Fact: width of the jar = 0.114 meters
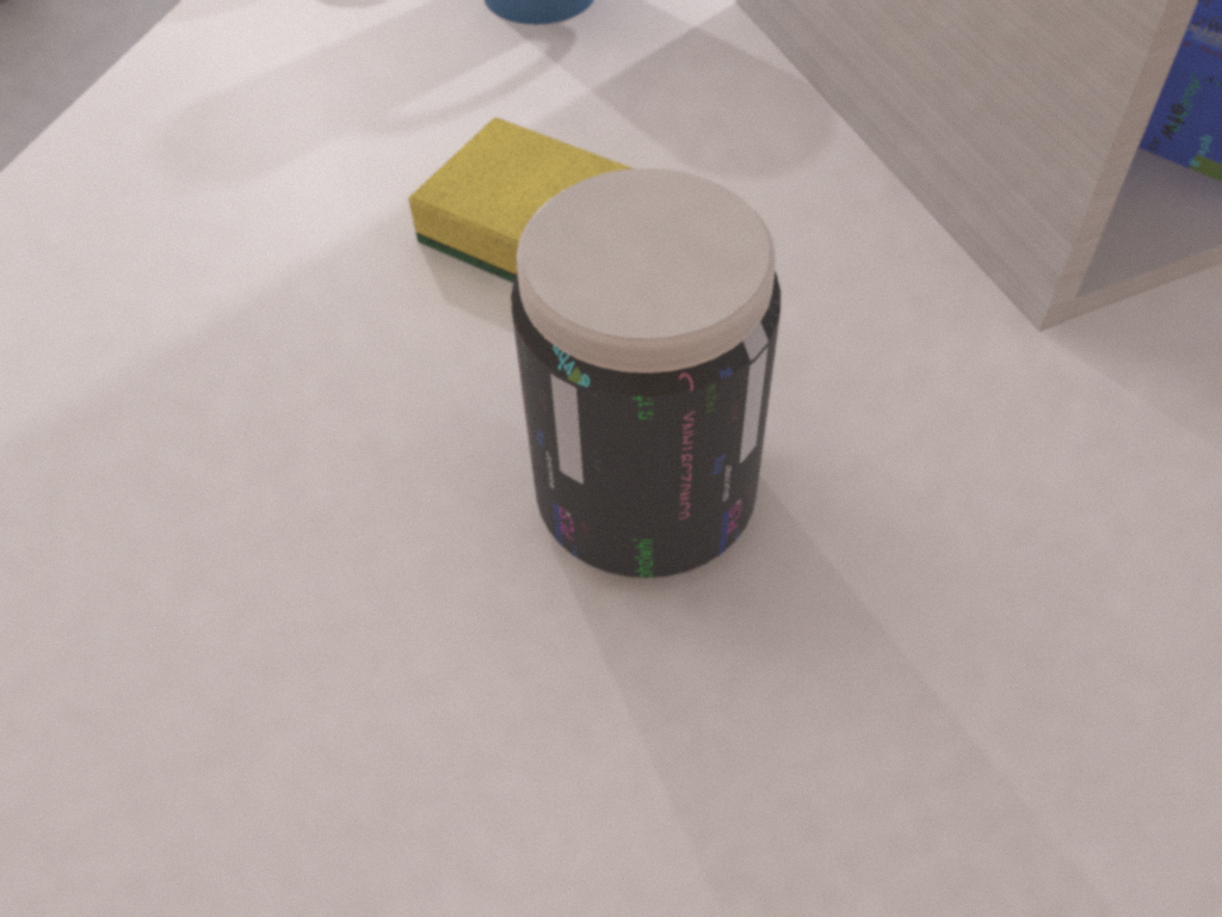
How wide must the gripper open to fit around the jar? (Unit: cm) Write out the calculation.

Actual span ≈ 11.4 cm, as given
So the width is 11.4 cm.
